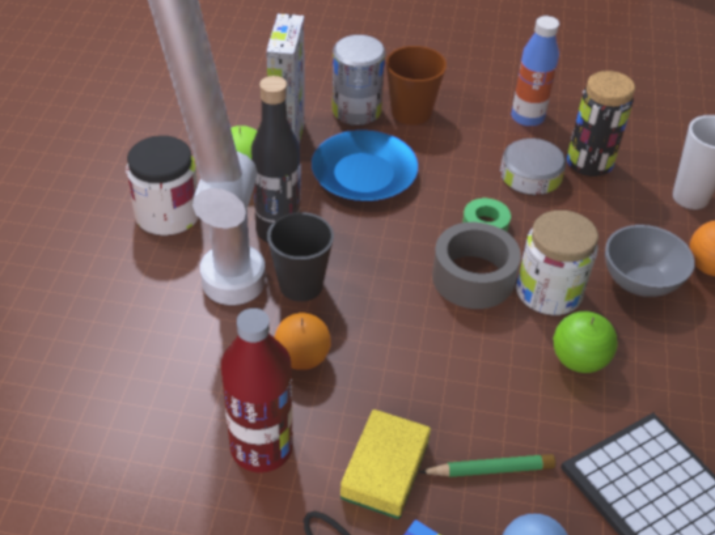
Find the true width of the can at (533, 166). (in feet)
0.3
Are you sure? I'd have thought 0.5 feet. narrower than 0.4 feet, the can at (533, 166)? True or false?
True
